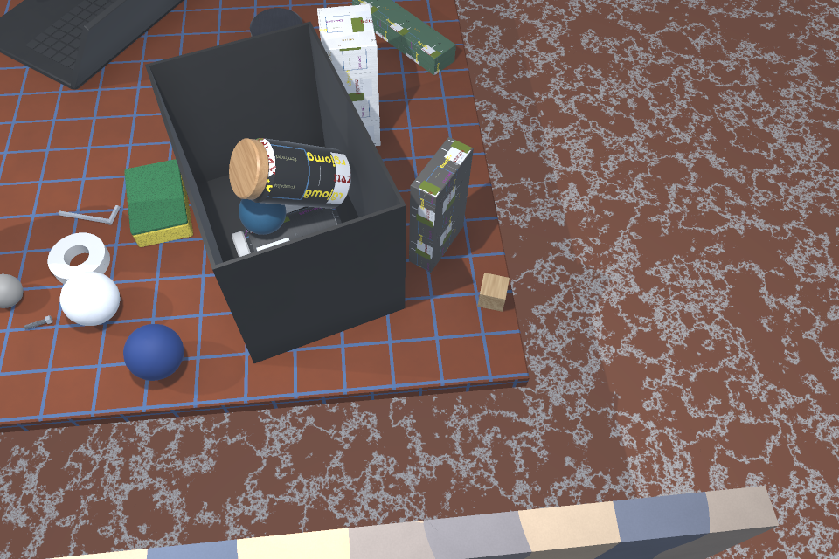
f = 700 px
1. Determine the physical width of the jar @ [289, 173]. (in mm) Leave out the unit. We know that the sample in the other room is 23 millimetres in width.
72
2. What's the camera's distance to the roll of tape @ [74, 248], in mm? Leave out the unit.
918
